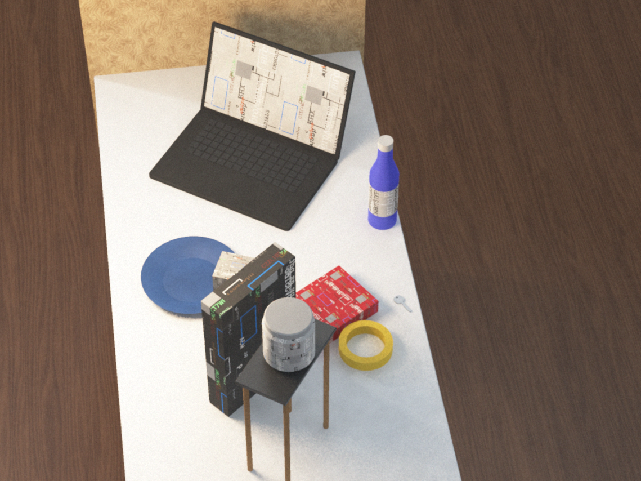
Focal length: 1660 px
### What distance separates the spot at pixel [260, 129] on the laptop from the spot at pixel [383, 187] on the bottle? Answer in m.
It's about 0.39 m.

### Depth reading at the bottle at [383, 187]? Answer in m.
Depth: 3.33 m.

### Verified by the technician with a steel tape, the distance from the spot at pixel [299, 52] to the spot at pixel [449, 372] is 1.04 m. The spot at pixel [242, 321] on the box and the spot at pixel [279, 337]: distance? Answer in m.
Straight line: 0.21 m.

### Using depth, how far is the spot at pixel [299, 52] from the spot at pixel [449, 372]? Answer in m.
Using the given value, 1.04 m.

